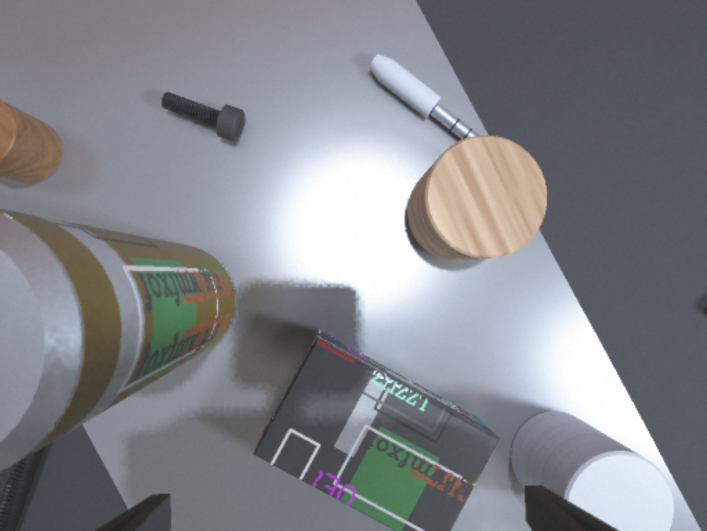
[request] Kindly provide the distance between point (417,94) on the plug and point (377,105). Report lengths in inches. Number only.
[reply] 0.8
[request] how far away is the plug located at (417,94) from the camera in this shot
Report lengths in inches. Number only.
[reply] 8.1
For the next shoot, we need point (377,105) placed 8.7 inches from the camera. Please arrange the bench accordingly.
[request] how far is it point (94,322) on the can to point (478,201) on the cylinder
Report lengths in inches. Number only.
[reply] 5.4
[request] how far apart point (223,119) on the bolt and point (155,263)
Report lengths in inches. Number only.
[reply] 3.8
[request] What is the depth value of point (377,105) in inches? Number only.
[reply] 8.5
